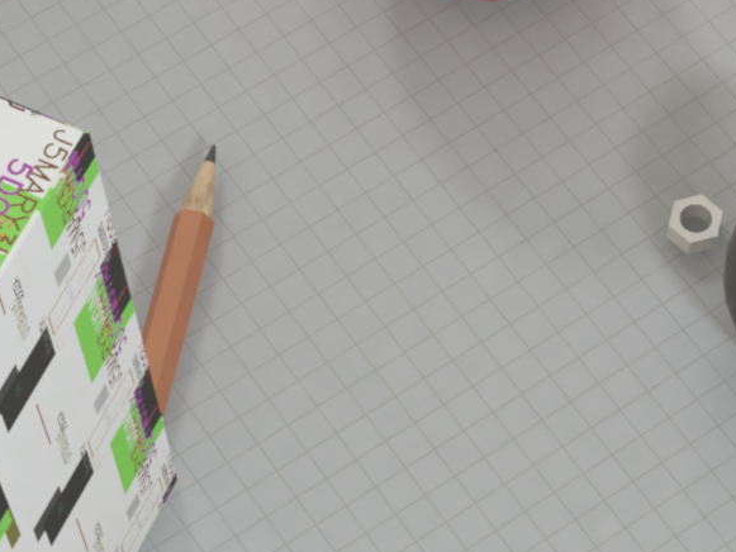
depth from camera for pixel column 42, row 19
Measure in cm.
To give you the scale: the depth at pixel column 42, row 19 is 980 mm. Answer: 98
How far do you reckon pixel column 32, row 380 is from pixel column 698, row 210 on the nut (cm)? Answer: 29
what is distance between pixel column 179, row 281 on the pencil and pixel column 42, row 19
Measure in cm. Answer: 12.7
